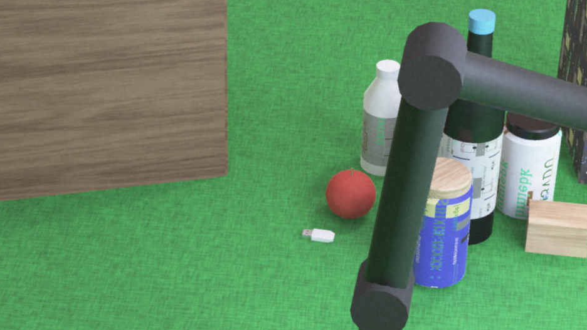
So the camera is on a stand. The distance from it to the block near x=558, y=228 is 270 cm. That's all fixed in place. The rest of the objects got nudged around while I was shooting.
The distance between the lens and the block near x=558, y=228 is 270 cm.
